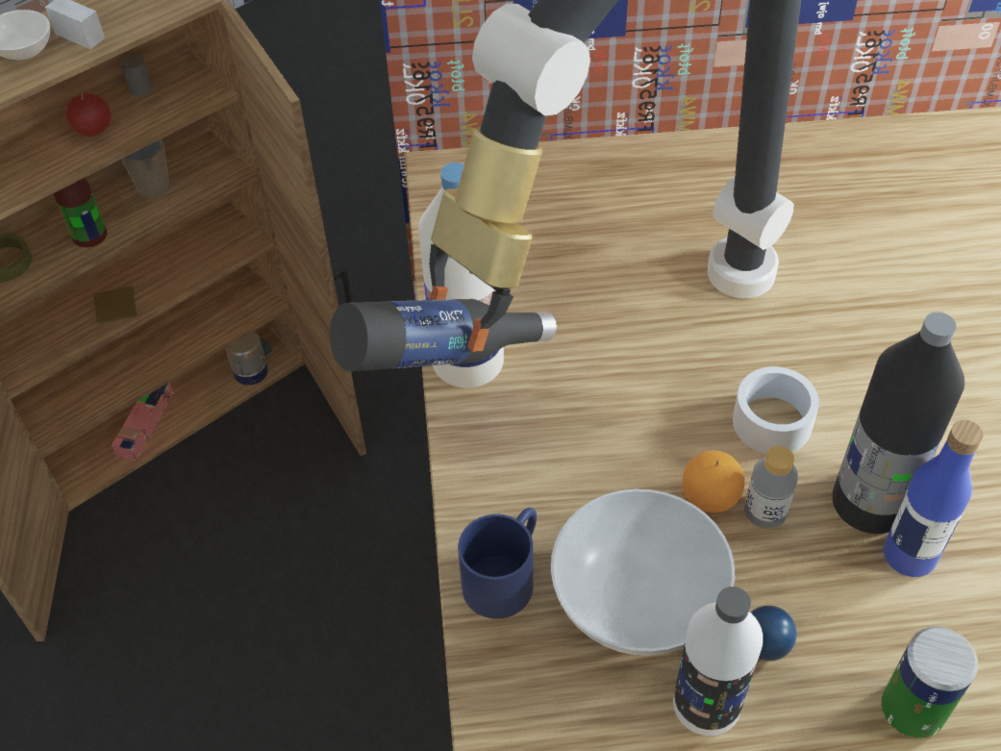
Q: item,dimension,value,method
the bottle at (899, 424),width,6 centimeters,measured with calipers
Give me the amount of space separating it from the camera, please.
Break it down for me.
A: Physical size = 6.0 cm (as stated)
Edge pixels: (862, 405), (941, 437)
Apparent size = √((941 − 862)² + (437 − 405)²) = 85 px
Focal length ≈ 1250 px
Depth = focal length × physical size ÷ apparent size = 1250 × 6.0 ÷ 85 = 88.2 cm
